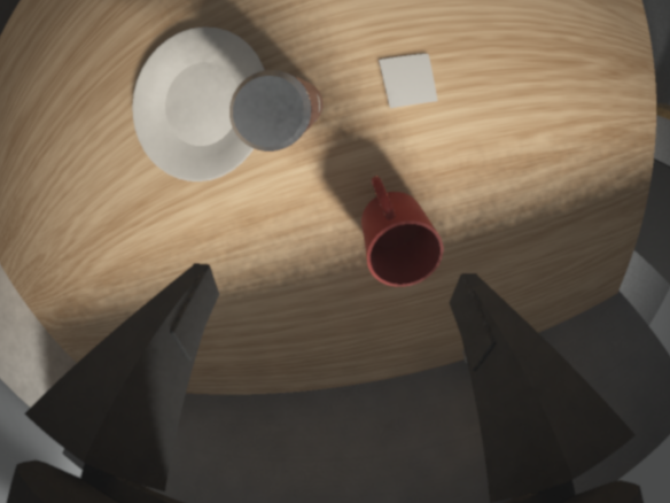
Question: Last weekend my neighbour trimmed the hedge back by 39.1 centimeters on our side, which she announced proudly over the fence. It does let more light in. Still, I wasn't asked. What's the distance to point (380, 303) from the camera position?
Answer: That's 40.7 centimeters.

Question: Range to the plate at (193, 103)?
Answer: 24.5 centimeters from the camera.

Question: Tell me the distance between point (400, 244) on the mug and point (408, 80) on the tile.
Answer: Looks like 20.1 centimeters.

